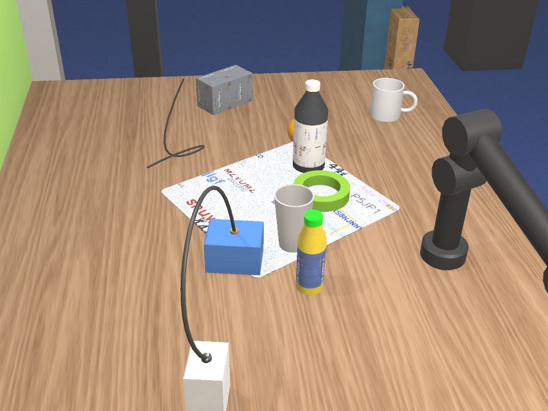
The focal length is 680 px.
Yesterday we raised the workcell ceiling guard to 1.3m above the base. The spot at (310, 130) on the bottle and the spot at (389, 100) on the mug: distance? roughly 0.32m
